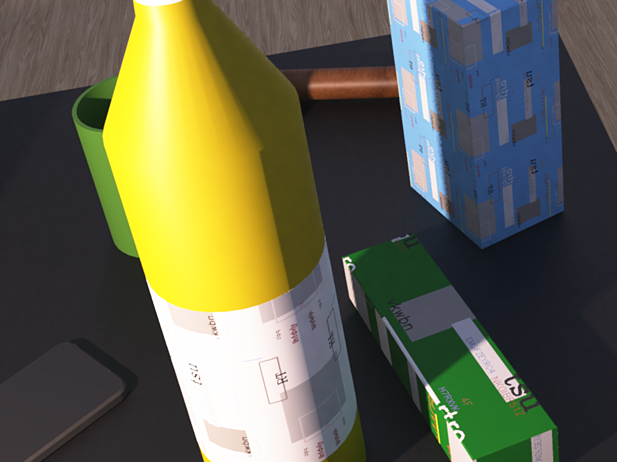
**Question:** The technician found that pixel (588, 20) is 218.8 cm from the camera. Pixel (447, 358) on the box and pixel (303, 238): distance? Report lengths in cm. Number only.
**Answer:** 16.2

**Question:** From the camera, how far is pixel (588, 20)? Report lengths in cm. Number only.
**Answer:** 218.8

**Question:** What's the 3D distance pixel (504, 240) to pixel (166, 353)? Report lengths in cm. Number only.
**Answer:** 23.4

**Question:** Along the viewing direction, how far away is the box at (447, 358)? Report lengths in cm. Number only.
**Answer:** 66.6

